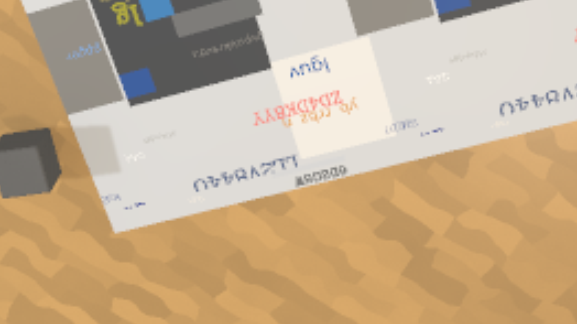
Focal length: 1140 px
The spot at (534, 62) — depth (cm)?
43.3 centimeters
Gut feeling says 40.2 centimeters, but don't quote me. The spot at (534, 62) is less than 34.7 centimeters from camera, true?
no
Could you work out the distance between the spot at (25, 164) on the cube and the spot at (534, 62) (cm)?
19.9 centimeters
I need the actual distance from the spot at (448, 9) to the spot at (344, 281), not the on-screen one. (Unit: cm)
12.3 centimeters
